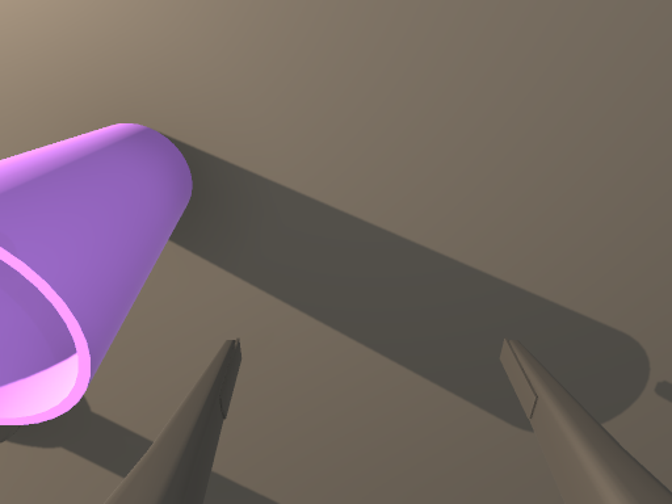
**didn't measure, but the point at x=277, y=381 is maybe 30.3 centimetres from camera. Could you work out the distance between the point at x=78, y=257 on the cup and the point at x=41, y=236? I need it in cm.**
0.9 centimetres.

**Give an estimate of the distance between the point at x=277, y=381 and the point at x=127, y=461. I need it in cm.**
13.5 centimetres.

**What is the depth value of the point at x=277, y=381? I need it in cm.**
25.1 centimetres.

